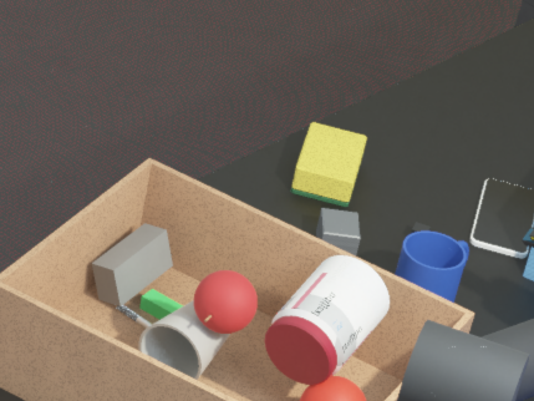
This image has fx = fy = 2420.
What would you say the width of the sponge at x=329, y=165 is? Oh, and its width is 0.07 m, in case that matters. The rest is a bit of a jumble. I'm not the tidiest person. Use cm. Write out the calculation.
Physical size ≈ 7.0 cm (your figure)
Answer: 7.0 cm
